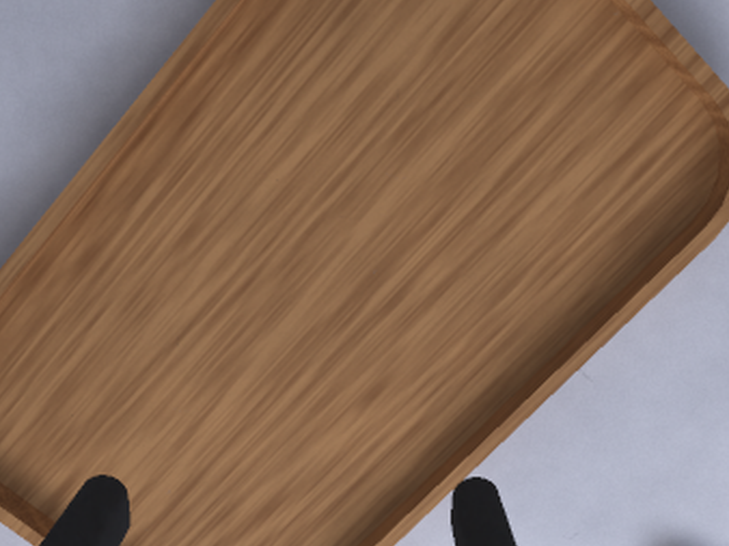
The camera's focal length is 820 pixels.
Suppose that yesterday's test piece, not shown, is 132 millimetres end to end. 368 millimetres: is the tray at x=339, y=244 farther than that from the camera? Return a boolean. False
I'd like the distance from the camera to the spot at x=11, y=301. About 244 millimetres
